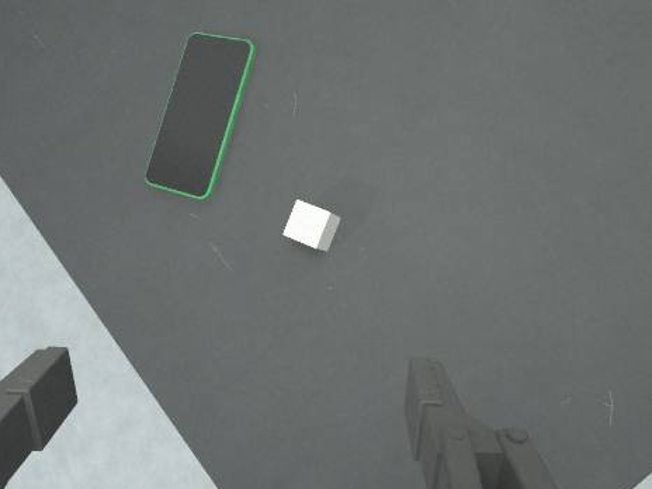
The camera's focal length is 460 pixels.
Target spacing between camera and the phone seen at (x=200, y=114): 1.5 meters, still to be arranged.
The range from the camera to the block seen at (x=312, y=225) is 0.358 meters.
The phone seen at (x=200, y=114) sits 0.424 meters from the camera.
